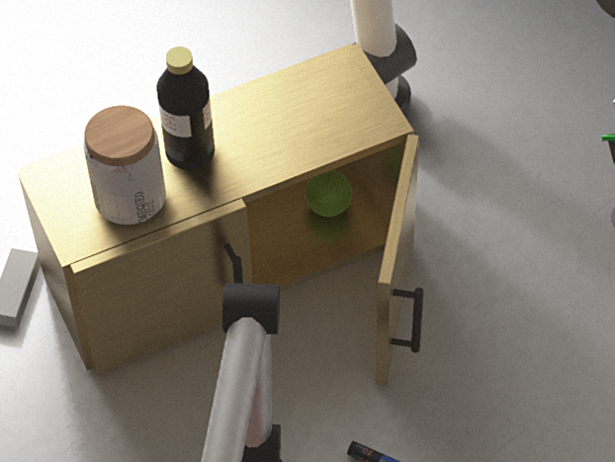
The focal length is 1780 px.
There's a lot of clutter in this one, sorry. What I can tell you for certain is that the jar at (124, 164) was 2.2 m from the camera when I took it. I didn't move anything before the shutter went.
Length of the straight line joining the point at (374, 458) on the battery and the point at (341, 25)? 0.79 m.
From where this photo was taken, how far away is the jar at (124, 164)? 2.2 m.
